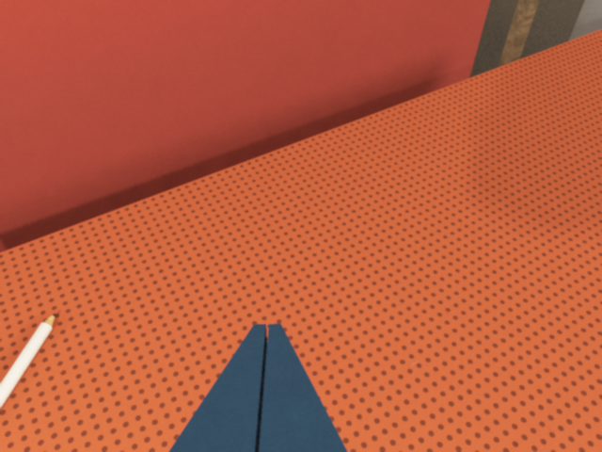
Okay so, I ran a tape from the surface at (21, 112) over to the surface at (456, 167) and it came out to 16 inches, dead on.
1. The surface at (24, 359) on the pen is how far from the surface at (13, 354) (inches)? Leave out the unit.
0.6
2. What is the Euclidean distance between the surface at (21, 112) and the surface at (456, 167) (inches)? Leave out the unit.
16
